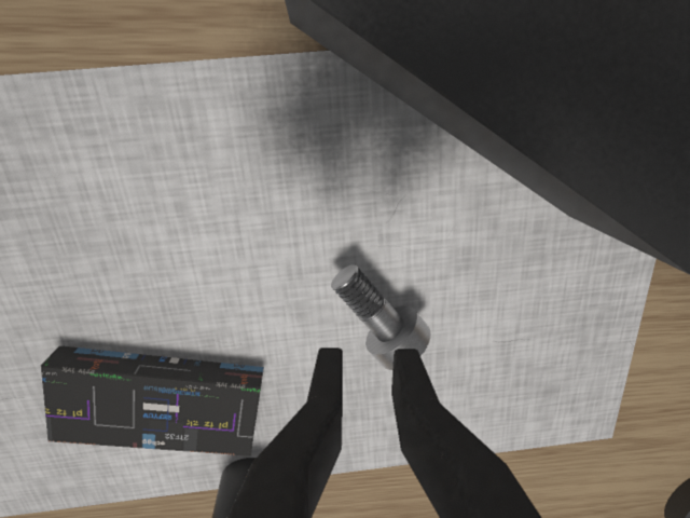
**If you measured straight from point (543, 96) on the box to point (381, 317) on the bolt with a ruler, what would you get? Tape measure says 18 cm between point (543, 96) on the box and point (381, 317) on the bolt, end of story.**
18 cm

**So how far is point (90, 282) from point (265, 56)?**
21.2 cm

